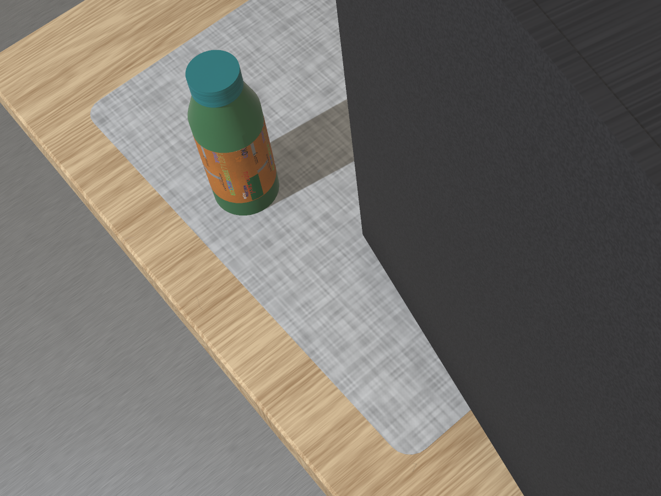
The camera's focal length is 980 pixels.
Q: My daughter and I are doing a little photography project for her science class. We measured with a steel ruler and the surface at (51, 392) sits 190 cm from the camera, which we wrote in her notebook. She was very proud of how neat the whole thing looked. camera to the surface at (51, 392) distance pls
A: The depth is 190 cm.
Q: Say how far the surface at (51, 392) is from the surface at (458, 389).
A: 139.5 cm
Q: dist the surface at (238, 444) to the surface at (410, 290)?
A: 121.7 cm
